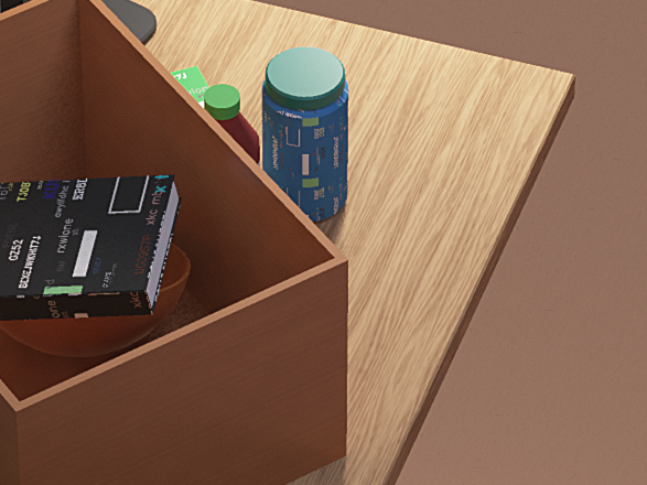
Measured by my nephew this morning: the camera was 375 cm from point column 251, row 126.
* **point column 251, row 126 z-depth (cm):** 375
